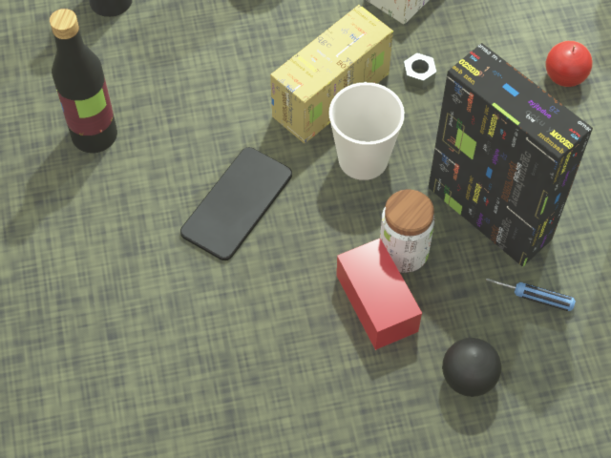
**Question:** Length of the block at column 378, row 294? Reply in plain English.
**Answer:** Probably 0.12 m.

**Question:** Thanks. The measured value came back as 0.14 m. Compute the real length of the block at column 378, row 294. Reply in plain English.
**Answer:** That's given as 0.14 m.

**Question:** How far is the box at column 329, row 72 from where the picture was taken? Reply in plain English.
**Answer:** 1.78 m from the camera.

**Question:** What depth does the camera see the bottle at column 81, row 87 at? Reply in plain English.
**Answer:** It's 1.7 m away.

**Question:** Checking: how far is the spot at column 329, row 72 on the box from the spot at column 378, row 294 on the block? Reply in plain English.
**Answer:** Straight line: 0.35 m.

